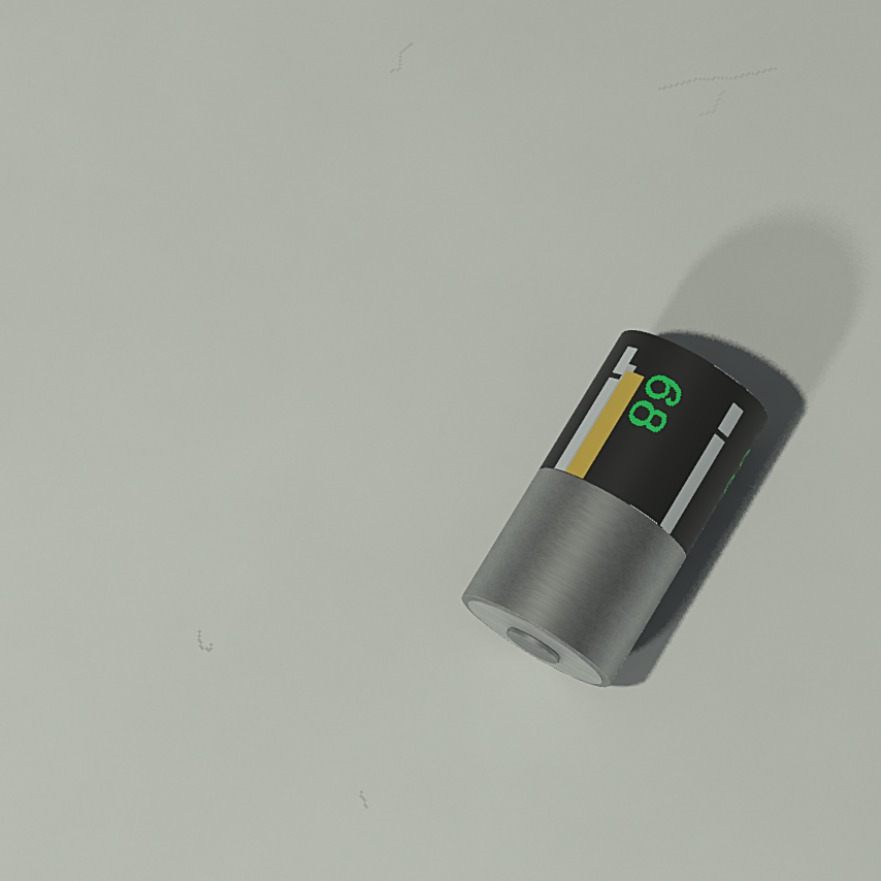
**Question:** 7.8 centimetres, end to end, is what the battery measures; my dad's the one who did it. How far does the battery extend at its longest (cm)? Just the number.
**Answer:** 7.8

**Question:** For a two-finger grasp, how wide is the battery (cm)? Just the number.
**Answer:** 3.9

